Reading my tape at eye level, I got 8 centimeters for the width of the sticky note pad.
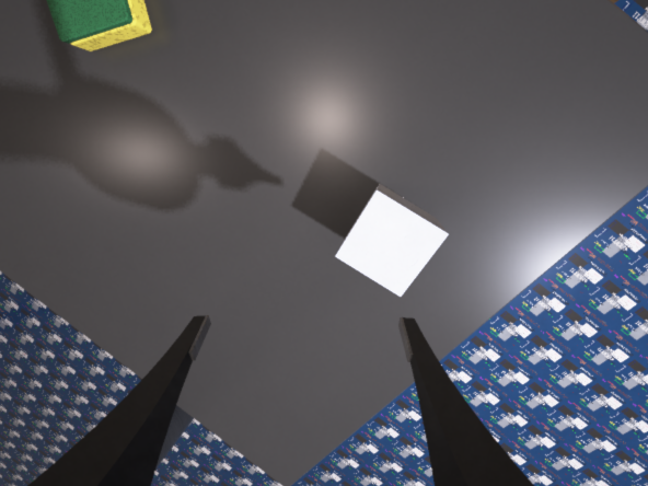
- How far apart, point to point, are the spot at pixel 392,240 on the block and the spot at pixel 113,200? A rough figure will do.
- Roughly 27 centimeters.
